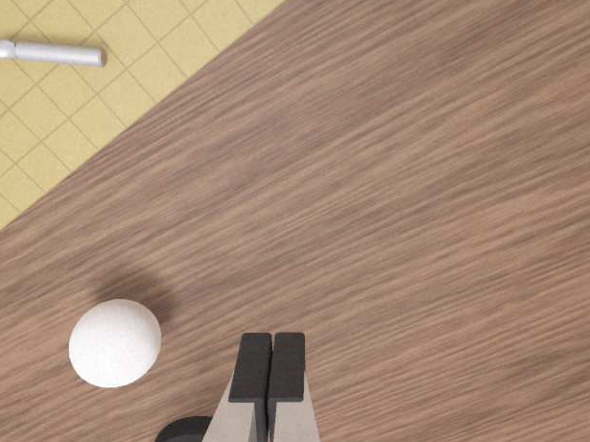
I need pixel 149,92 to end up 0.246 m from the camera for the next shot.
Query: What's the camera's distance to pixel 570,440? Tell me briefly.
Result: Approximately 0.372 m.
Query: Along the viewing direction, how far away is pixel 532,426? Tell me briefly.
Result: Estimated at 0.366 m.
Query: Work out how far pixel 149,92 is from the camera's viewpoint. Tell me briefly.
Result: About 0.257 m.
